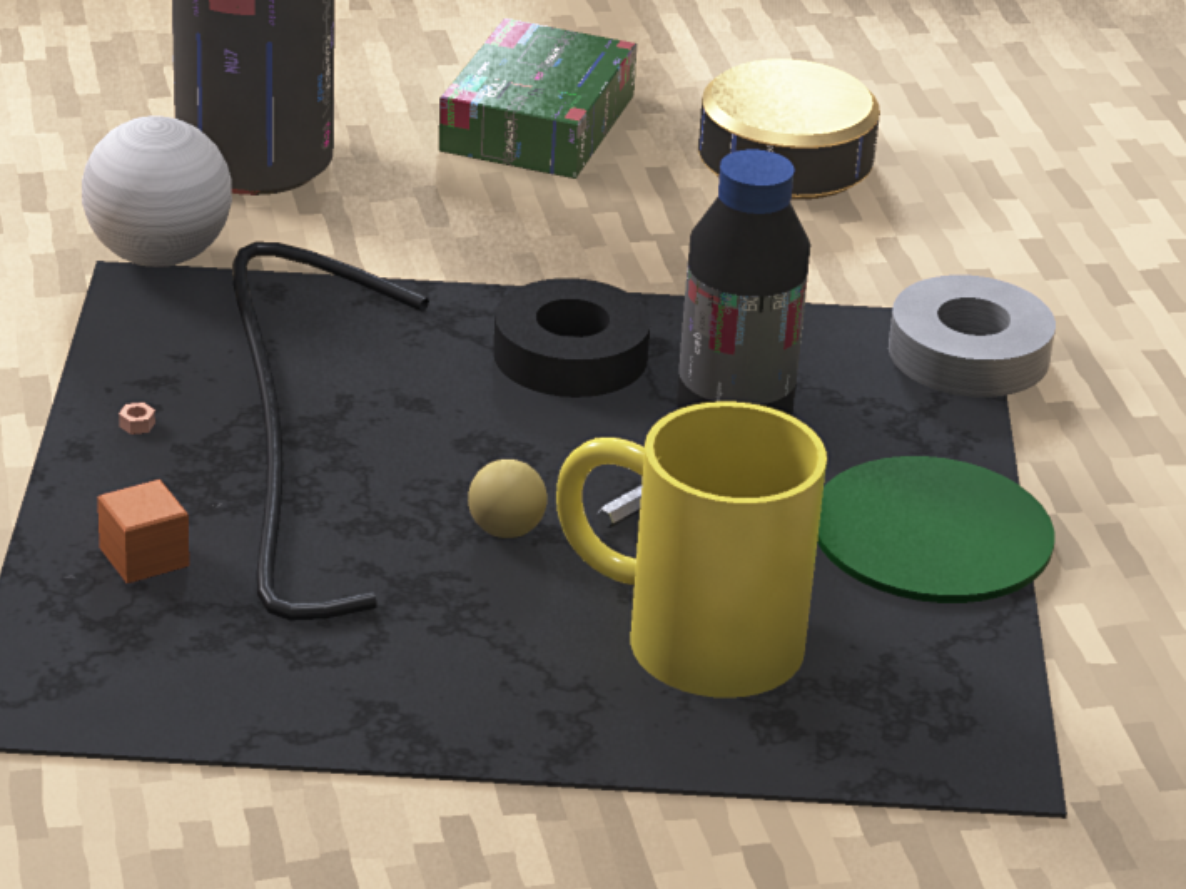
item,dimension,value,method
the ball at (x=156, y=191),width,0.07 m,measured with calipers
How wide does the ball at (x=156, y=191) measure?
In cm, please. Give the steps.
True size = 7.0 cm (your figure)
There's nothing to calculate: the width is 7.0 cm.
